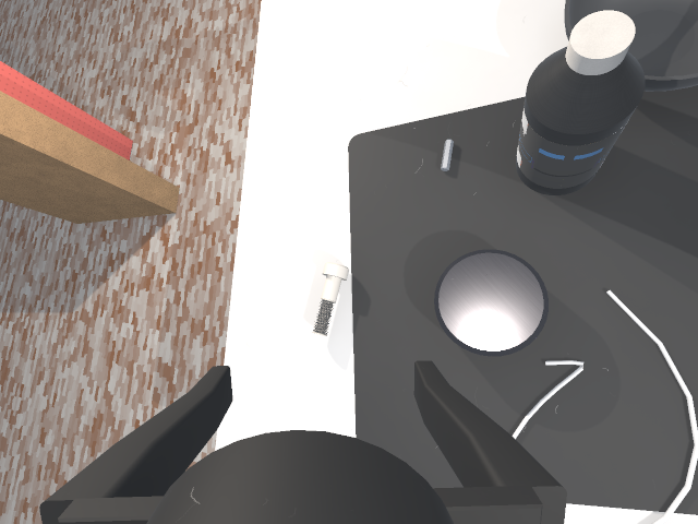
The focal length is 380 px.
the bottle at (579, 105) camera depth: 22.7 cm.
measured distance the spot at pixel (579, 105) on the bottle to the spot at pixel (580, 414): 22.2 cm.
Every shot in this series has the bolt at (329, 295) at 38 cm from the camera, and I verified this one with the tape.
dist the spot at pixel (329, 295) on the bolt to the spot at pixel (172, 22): 188.9 cm.
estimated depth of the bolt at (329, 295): 38 cm.
